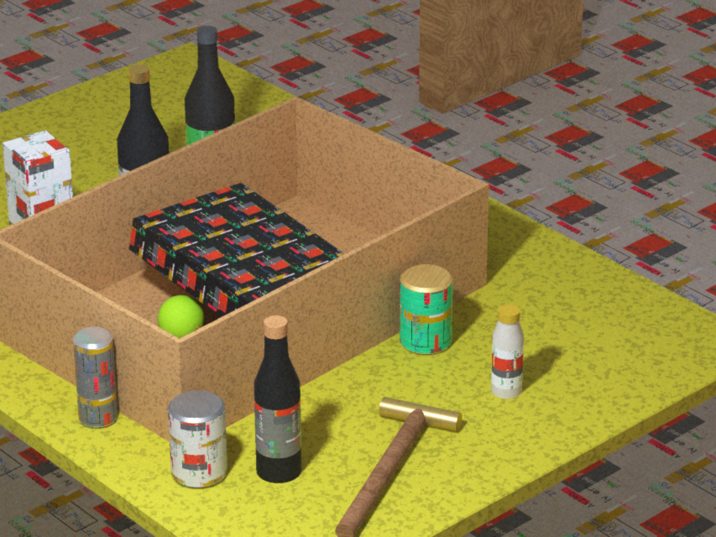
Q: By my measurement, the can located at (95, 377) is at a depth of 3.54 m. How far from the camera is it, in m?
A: 3.54
